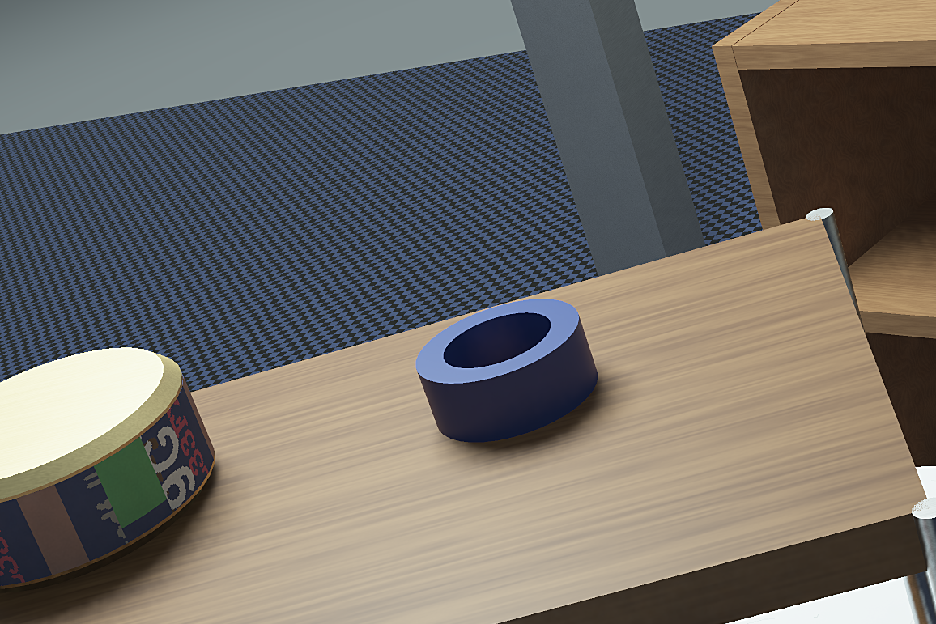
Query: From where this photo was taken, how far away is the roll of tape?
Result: Somewhere near 21.1 inches.
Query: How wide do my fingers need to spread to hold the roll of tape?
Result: My estimate is 1.9 inches.
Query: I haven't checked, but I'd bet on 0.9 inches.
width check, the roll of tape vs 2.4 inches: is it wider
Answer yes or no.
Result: No
